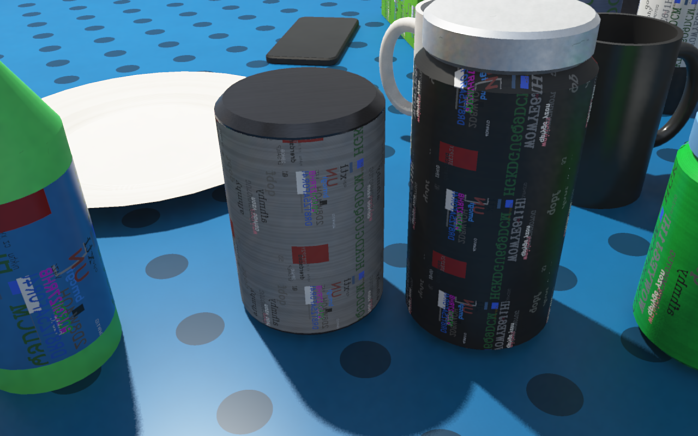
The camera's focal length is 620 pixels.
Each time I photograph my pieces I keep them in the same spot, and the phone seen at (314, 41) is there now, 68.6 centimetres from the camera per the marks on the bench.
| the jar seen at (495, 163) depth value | 23.5 centimetres |
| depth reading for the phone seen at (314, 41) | 68.6 centimetres |
